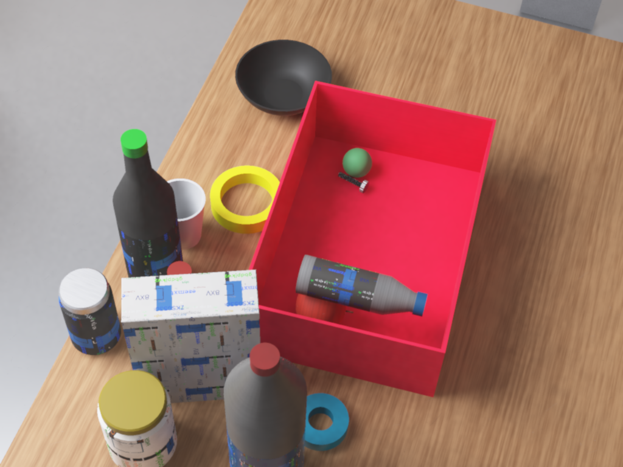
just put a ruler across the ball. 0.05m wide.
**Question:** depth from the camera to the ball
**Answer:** ~1.88m

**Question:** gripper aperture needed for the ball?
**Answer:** 0.05m

